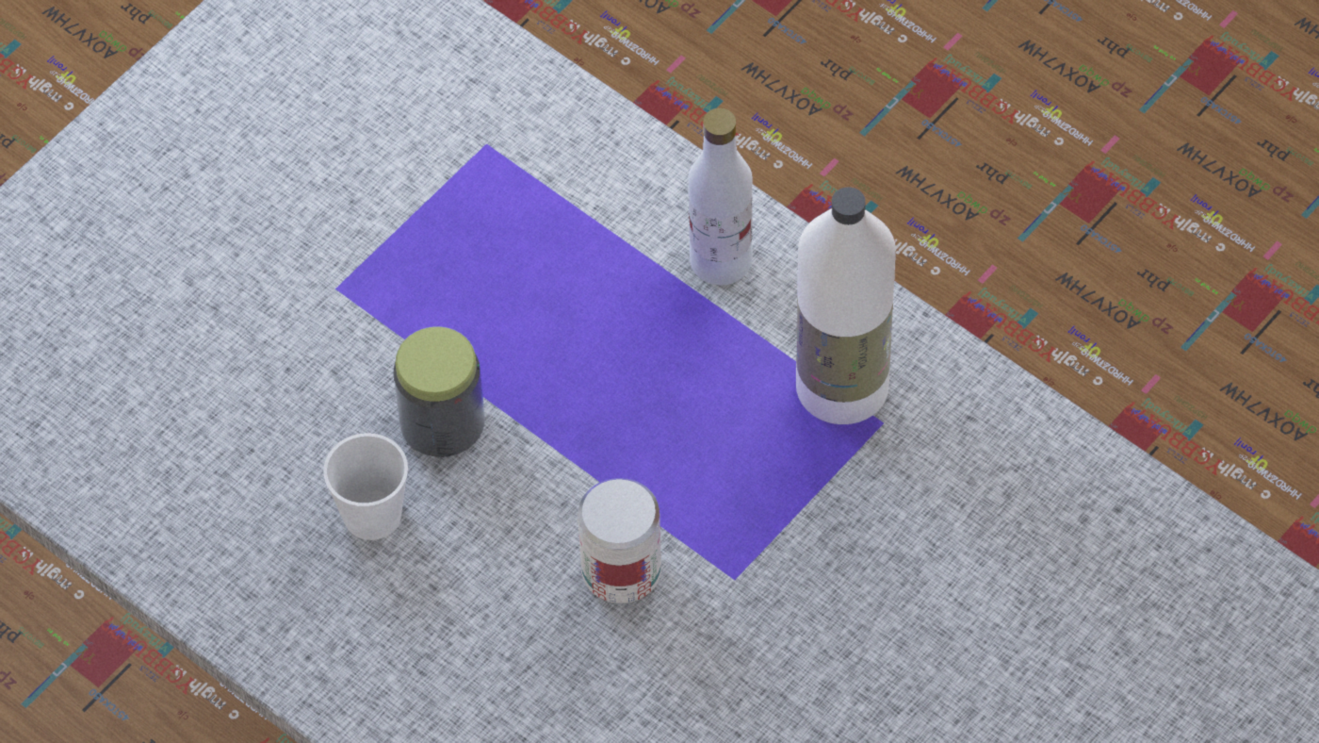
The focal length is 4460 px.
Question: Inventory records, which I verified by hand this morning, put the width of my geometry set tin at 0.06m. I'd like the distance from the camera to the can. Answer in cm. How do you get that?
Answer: Real size ≈ 7.2 cm
Opposite edges: (579, 542), (659, 539)
Size in pixels = √((659 - 579)² + (542 - 539)²) = 80 px
Depth = focal length · real size / size in pixels = 4460 · 7.2 / 80 = 401.4 cm
